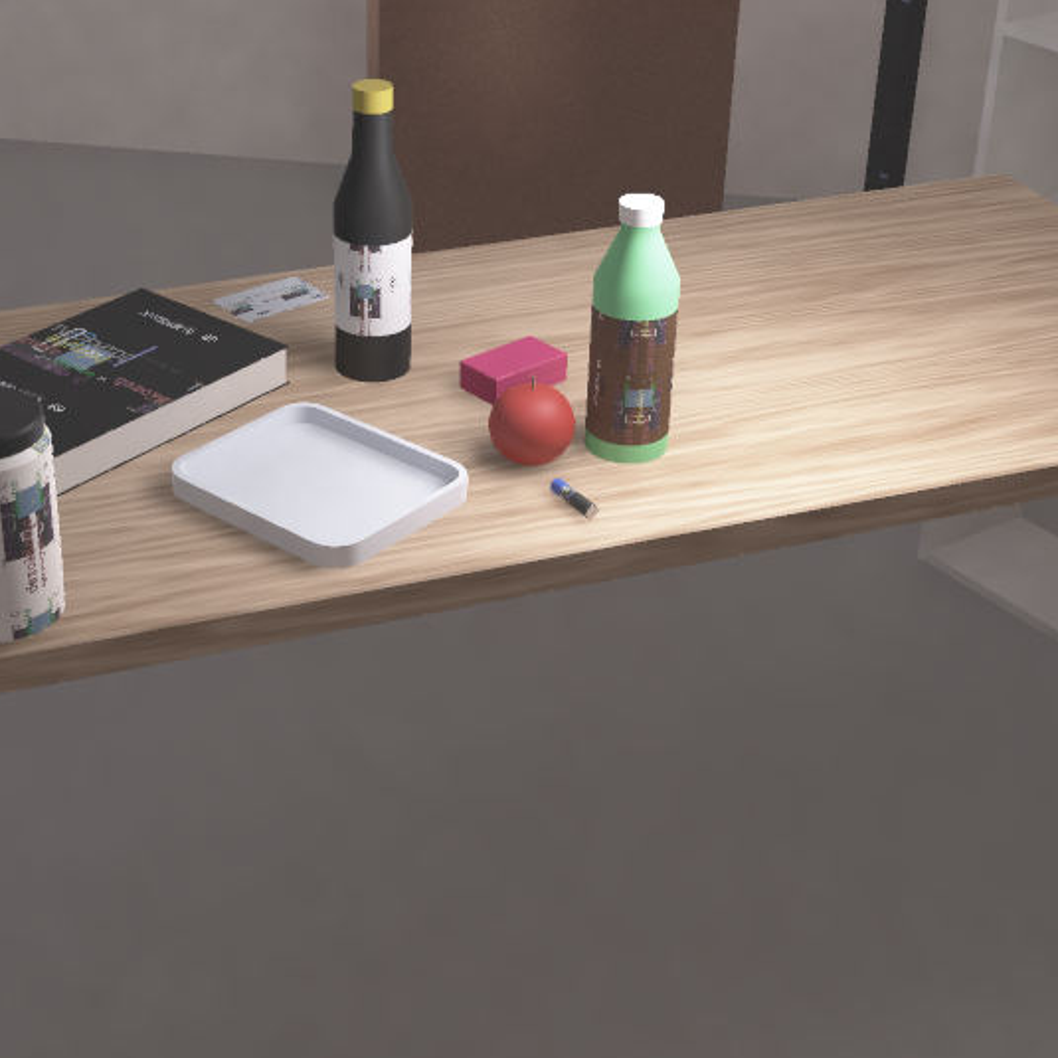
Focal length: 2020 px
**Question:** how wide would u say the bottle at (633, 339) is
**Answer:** around 0.06 meters

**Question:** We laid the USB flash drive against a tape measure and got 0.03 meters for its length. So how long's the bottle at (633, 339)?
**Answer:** around 0.2 meters

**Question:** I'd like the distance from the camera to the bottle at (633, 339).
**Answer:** around 1.41 meters

